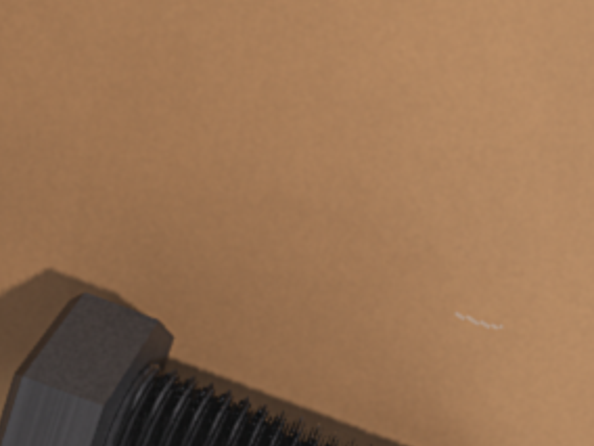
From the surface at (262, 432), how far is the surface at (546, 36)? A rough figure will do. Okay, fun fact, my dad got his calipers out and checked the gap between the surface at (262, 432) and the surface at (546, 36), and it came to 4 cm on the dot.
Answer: Straight line: 4 cm.
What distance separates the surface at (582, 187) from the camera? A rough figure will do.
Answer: The camera is 8 cm from the surface at (582, 187).
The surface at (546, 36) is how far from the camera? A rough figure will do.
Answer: Depth: 8 cm.
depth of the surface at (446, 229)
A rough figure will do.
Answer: It's 8 cm away.
